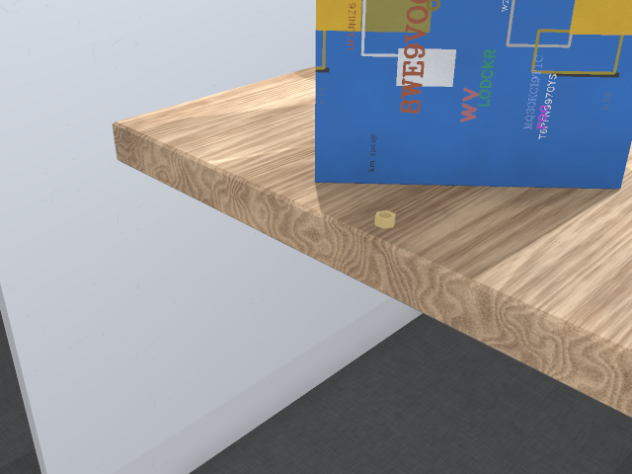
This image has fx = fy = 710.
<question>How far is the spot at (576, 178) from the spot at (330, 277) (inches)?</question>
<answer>roughly 32 inches</answer>
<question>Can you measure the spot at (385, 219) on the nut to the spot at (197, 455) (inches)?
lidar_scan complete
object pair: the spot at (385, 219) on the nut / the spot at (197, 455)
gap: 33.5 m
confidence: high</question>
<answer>Roughly 33.5 inches. The 33.5 m figure must have the wrong number or unit.</answer>
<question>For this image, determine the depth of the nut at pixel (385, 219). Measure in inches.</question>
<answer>roughly 13.9 inches</answer>
